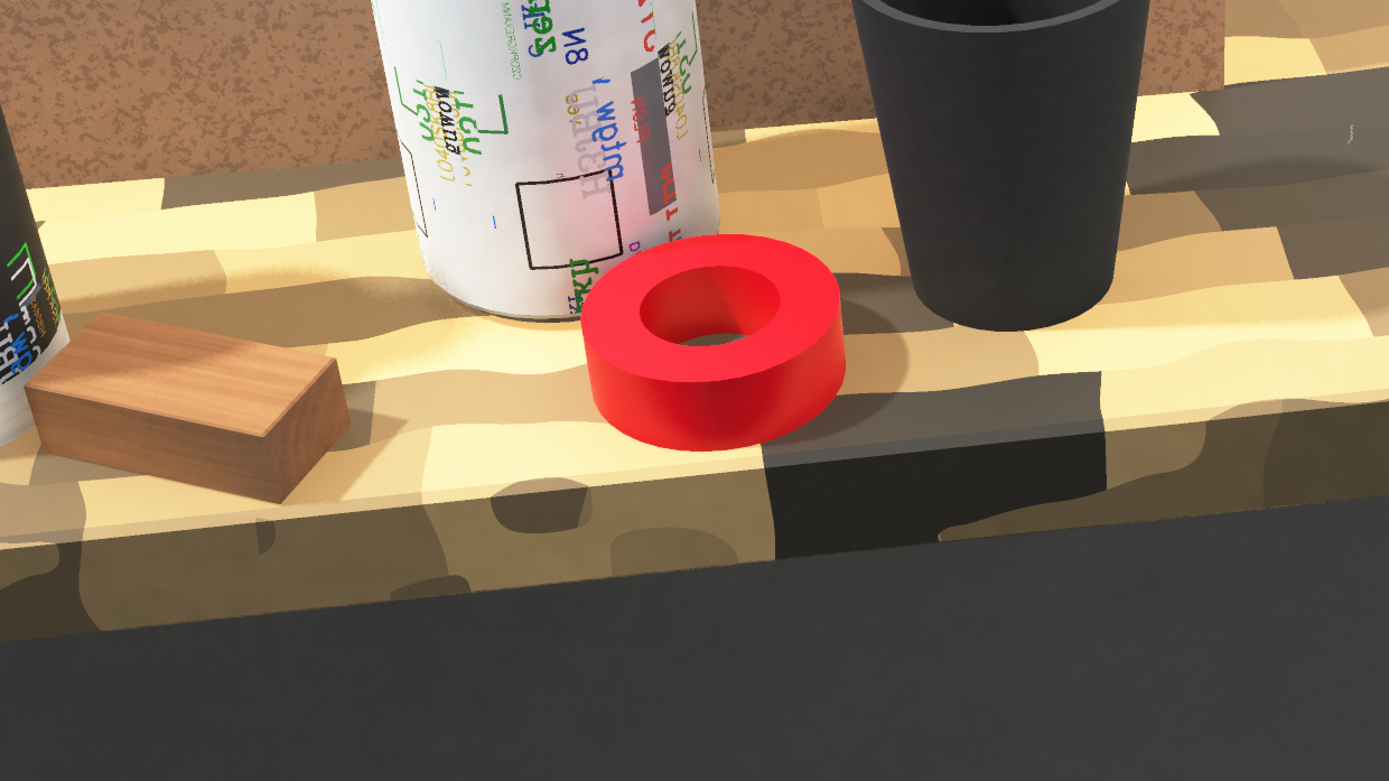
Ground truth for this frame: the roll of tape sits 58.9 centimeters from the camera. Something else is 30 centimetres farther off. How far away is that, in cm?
88.9
